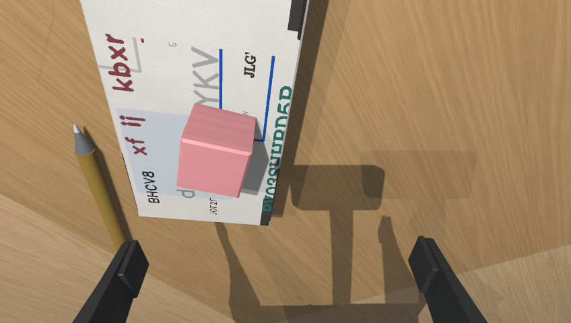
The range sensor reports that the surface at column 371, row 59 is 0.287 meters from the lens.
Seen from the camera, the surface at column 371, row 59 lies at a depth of 0.287 meters.
